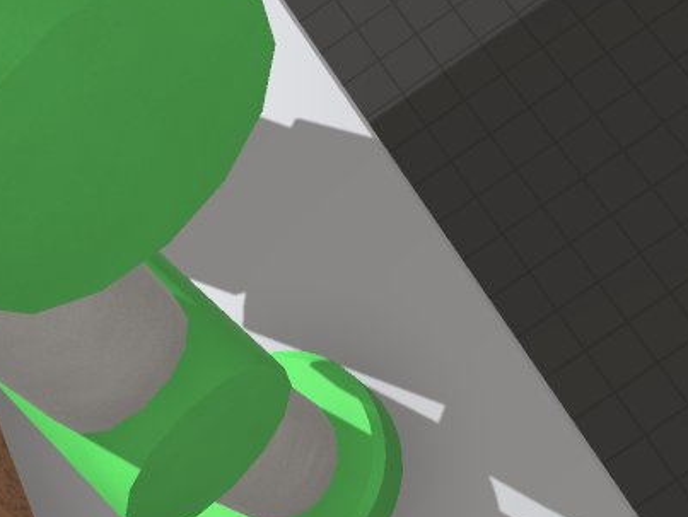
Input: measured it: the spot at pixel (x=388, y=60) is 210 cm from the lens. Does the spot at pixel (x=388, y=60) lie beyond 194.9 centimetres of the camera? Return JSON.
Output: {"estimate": true}
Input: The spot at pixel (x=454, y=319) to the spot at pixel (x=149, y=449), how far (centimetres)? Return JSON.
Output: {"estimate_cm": 29.6}
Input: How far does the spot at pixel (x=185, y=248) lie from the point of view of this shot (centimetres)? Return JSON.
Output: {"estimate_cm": 89.4}
